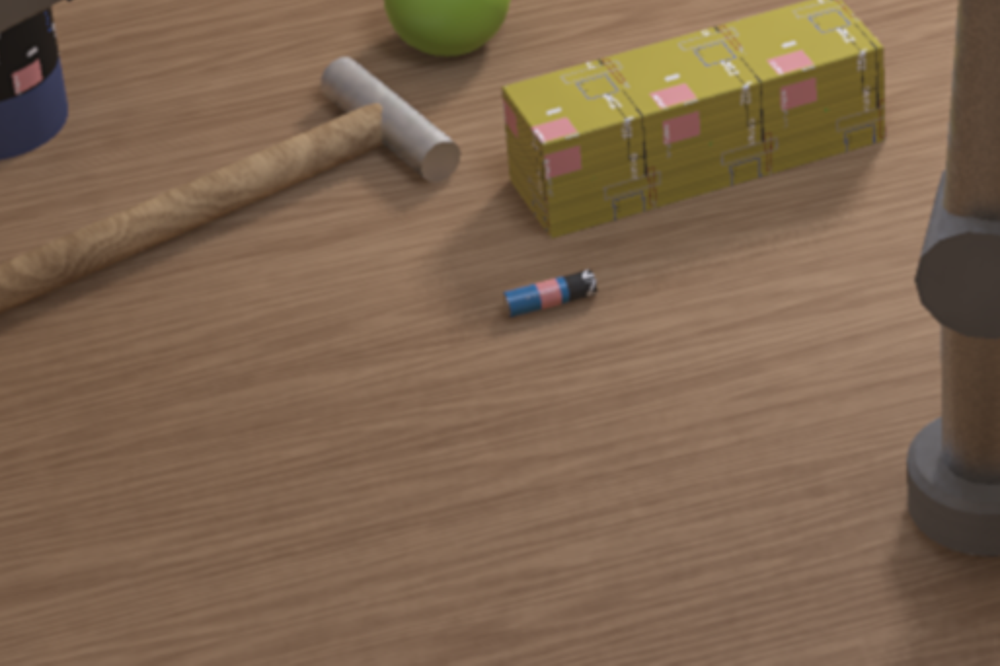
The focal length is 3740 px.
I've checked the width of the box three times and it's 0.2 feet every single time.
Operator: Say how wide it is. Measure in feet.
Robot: 0.2
